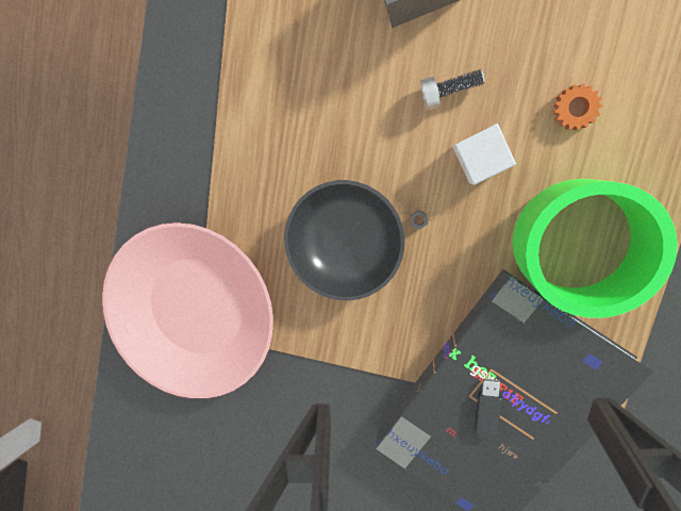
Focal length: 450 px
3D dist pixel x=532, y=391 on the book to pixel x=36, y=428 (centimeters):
178
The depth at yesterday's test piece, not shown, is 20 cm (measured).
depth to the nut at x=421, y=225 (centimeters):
35.7
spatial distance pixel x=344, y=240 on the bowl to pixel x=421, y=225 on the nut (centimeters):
6.4
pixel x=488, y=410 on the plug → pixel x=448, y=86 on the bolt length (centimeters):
24.4
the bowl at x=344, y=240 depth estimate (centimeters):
37.3
